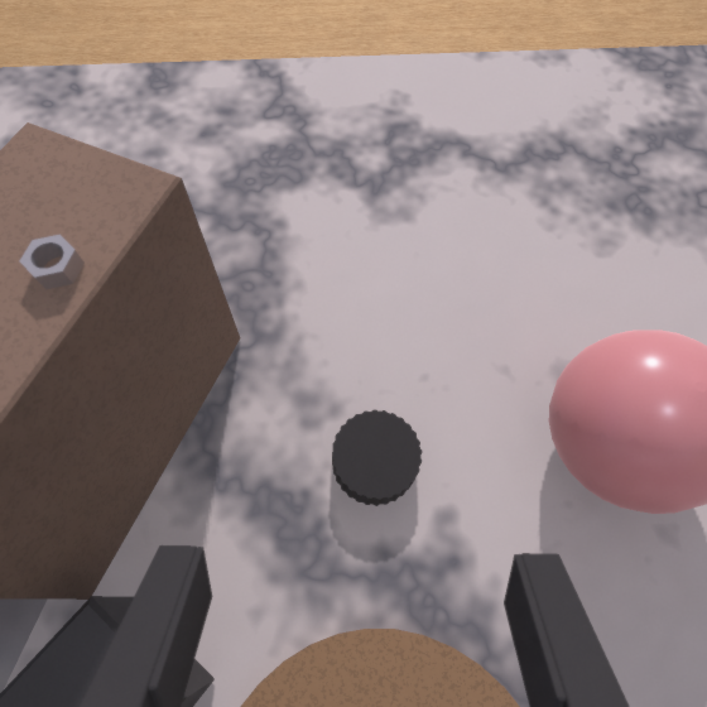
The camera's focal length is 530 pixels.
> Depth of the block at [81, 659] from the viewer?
~0.13 meters
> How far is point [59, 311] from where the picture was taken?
~0.111 meters
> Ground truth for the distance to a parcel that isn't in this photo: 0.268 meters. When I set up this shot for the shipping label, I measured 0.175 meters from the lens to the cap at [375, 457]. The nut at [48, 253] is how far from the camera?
~0.114 meters
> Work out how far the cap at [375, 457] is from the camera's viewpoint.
0.175 meters
